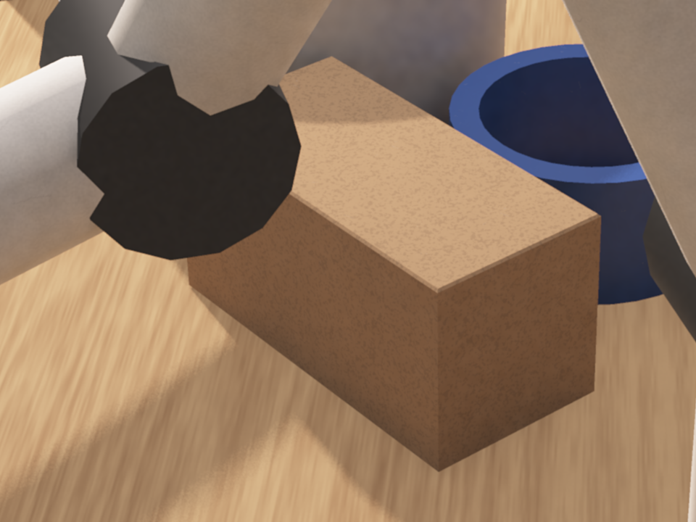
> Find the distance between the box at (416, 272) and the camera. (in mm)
Approximately 682 mm.
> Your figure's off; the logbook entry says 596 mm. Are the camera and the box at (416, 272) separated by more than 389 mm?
Yes.
